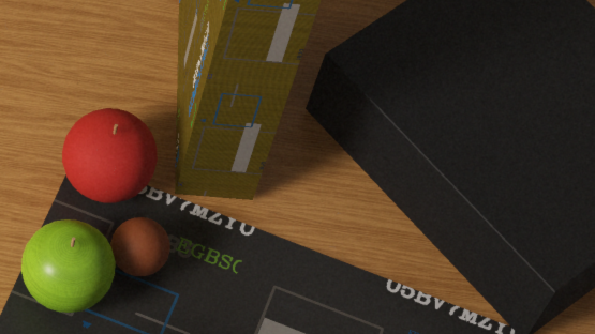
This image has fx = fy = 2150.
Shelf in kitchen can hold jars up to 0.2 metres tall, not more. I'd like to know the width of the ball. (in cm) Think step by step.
Distance from the camera ≈ 153.9 cm
Opposite edges: (114, 253), (169, 239)
Size in pixels = √((169 − 114)² + (253 − 239)²) = 57 px
Real size = distance from the camera × size in pixels ÷ focal length = 153.9 × 57 ÷ 2150 = 4.1 cm
